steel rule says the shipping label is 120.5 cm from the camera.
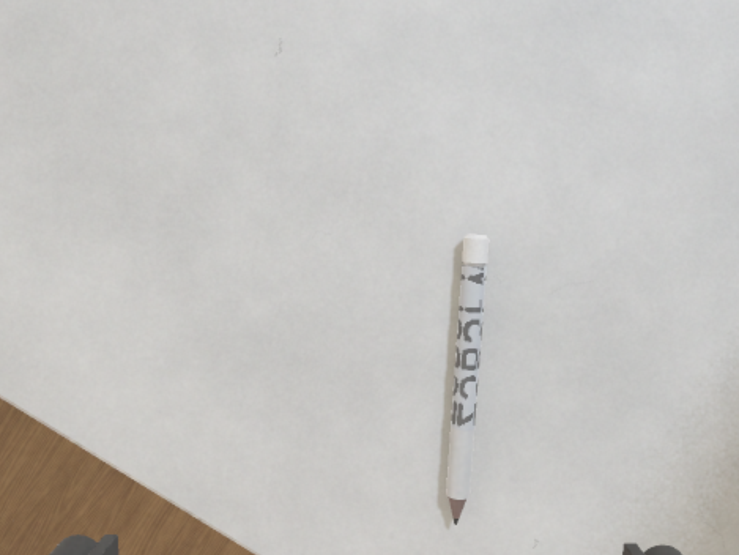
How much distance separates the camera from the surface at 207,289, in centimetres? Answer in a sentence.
The depth is 20 cm.
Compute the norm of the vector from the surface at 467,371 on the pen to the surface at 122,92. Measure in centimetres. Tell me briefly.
approx 12.7 cm
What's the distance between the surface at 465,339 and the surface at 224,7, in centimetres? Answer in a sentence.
My estimate is 11.5 cm.
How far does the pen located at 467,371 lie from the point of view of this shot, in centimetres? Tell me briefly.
Maybe 19.6 cm.
